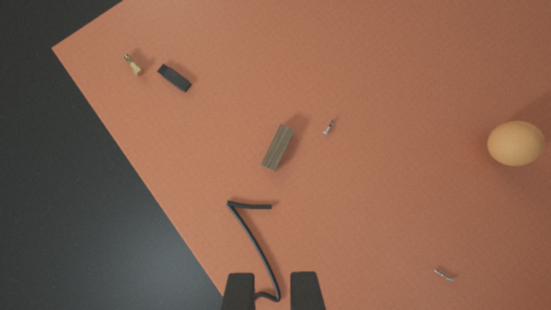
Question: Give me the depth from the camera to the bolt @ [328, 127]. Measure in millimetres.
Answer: 409 mm

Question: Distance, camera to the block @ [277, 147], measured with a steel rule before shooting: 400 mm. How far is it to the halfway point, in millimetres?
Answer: 200 mm

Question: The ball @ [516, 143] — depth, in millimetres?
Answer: 361 mm

